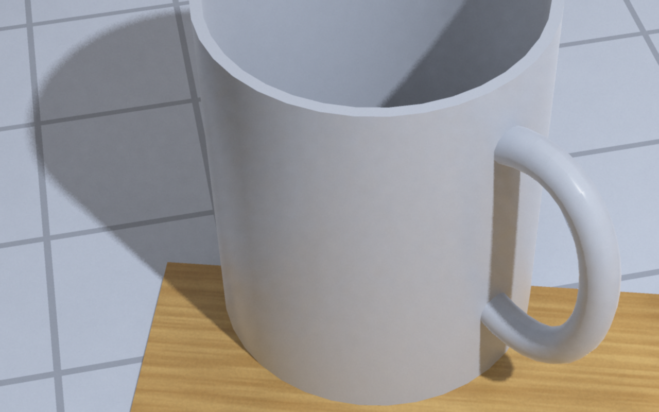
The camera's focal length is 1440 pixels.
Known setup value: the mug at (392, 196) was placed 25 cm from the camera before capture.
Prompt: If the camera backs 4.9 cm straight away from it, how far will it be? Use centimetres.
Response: 29.9 cm.

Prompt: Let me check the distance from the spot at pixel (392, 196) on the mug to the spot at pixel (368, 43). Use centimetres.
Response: 6.8 cm.

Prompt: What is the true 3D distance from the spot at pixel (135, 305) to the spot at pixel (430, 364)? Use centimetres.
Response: 7 cm.

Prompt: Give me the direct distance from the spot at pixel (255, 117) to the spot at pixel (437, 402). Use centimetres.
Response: 8.2 cm.

